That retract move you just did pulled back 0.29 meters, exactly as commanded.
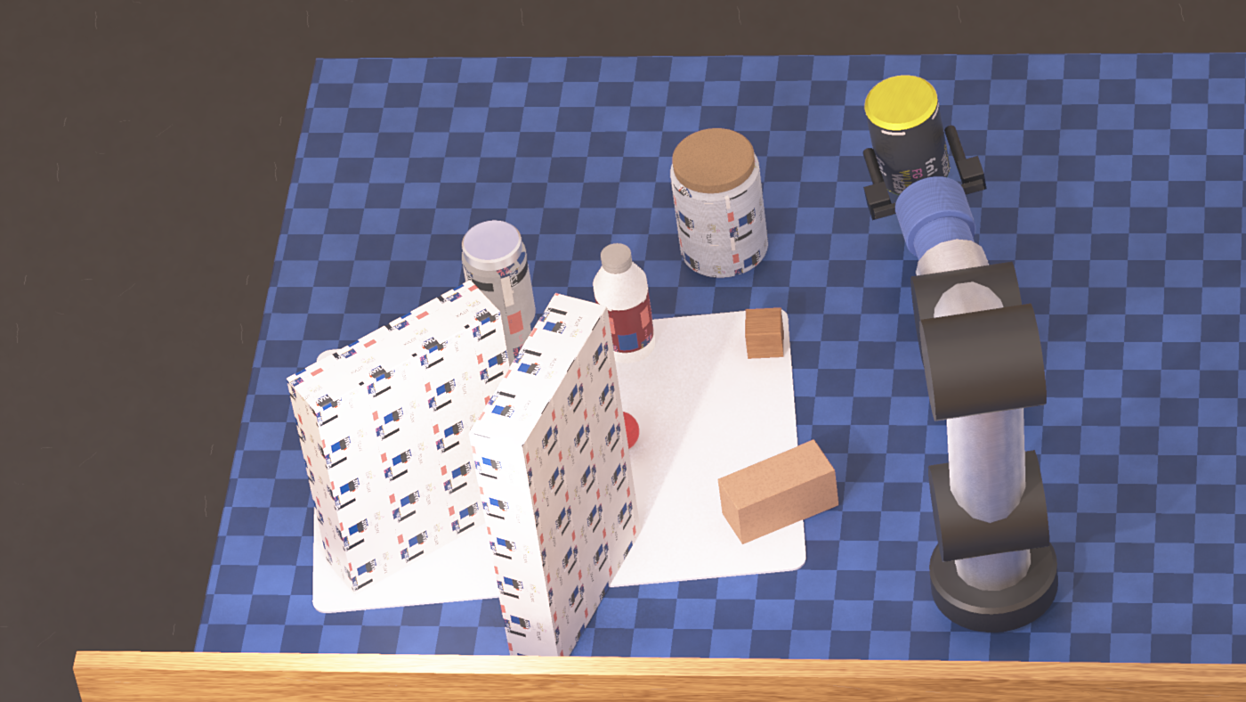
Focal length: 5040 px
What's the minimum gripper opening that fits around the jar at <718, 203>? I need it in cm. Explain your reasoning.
Depth ≈ 507.8 cm
Edge pixels: (675, 207), (762, 197)
Apparent span = √((762 − 675)² + (207 − 197)²) = 88 px
Physical span = depth × apparent span / focal length = 507.8 × 88 / 5040 = 8.9 cm
